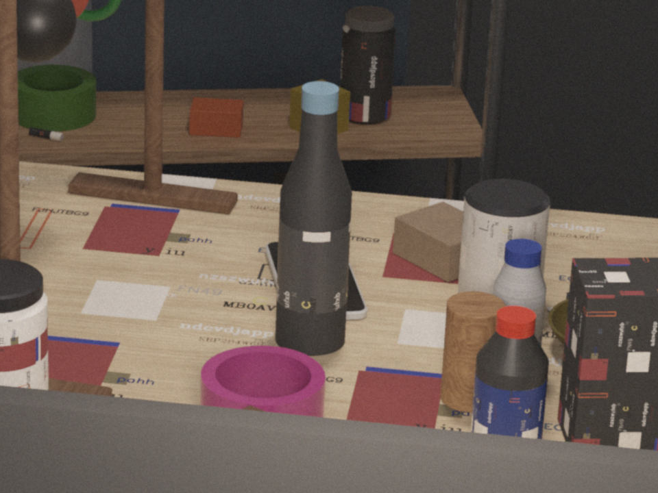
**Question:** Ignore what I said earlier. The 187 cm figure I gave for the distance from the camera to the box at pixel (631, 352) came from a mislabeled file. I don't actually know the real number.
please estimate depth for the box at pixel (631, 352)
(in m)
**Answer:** Close to 1.86 m.

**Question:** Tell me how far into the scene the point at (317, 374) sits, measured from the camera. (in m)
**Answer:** 1.91 m from the camera.

